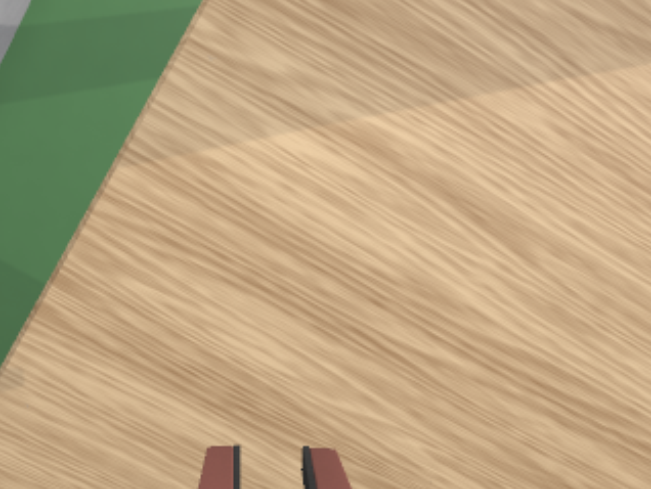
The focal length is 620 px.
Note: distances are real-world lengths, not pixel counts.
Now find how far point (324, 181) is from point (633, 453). 16 cm
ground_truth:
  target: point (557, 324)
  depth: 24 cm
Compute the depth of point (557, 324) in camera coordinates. 24 cm
